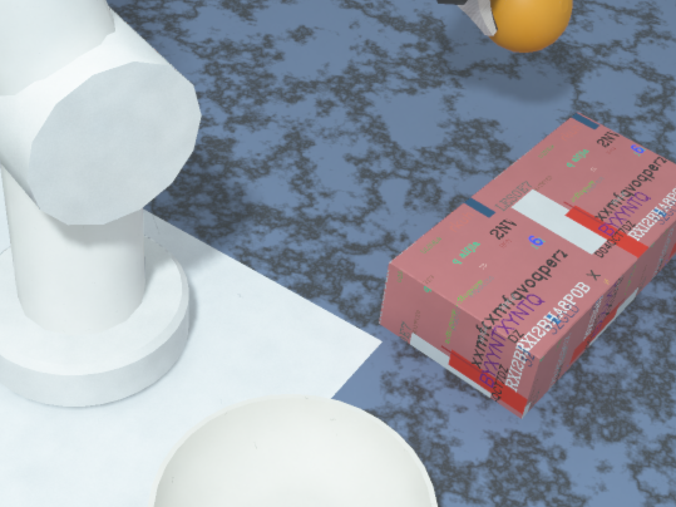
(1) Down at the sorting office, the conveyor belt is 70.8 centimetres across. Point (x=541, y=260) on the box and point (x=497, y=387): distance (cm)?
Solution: Approximately 8.4 centimetres
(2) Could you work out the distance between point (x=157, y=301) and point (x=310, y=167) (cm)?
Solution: Approximately 19.9 centimetres
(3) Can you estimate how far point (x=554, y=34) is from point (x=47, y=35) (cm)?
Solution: Approximately 37.5 centimetres
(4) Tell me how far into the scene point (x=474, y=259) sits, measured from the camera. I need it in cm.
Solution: Approximately 69.6 centimetres
